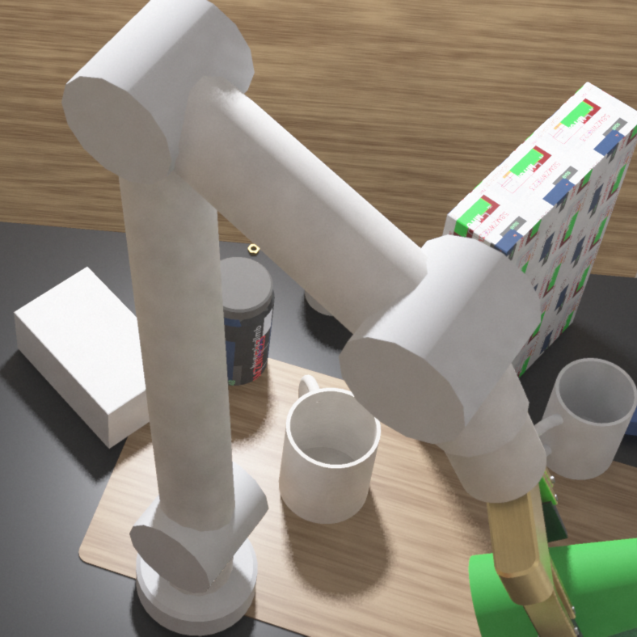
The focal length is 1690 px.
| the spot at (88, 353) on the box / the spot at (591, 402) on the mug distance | 46 cm |
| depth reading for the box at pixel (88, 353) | 153 cm |
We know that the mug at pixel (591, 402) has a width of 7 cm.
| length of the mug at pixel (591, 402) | 11 cm |
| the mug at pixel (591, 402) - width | 7 cm |
